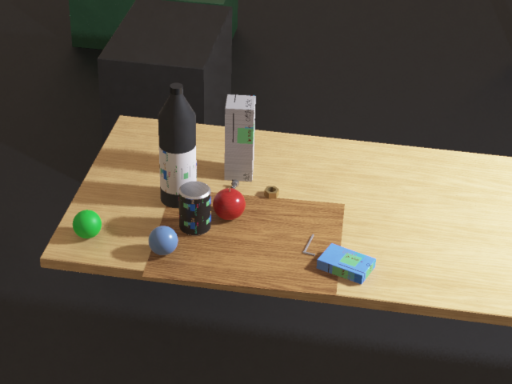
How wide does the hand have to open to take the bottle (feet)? 0.3 ft.
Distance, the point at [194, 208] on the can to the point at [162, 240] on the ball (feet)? 0.4 ft.
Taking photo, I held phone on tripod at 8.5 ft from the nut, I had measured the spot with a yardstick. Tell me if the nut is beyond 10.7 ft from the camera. No.
